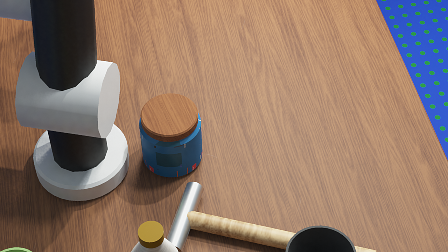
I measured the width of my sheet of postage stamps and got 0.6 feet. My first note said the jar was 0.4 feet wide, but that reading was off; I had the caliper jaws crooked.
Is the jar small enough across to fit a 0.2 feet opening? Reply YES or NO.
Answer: NO
